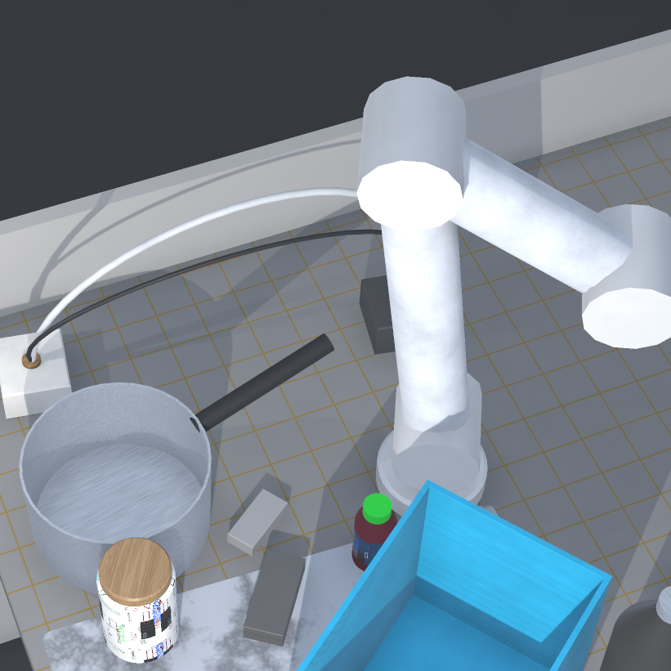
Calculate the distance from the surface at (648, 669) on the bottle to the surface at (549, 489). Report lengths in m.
Approx. 0.42 m
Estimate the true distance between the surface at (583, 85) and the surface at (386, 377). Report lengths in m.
Approx. 0.46 m
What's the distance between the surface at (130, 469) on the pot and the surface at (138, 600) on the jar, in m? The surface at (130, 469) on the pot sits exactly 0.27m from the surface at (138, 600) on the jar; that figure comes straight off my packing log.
0.27 m
